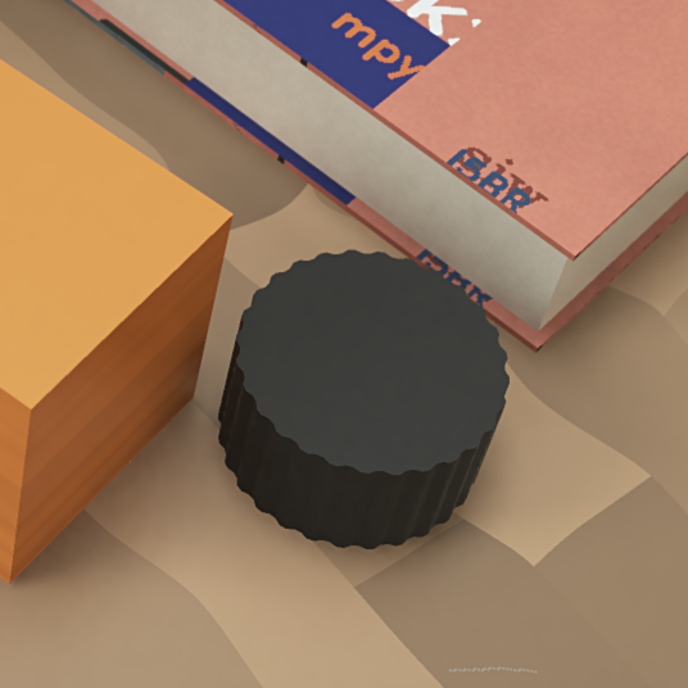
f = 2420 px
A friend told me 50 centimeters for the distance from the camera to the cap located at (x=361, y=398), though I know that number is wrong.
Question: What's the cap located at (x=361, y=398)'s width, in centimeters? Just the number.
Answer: 3

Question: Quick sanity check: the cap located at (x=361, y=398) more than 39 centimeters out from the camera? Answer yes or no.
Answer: no

